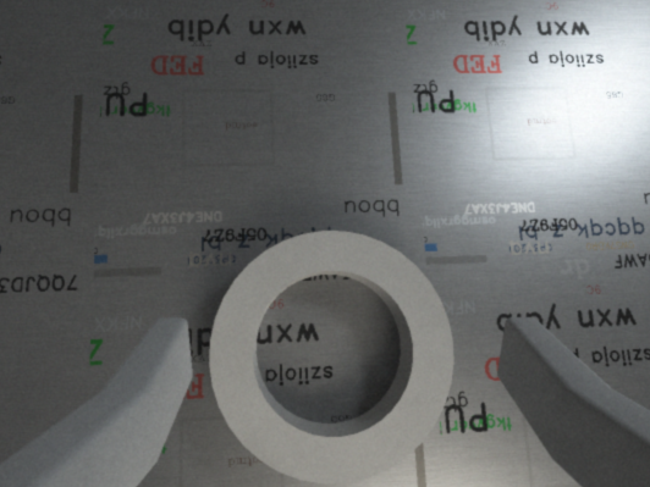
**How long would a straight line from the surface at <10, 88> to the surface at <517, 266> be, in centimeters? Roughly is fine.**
30

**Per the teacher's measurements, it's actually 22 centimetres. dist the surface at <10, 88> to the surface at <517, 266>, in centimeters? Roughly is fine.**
22

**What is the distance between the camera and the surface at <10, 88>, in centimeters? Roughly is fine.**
18

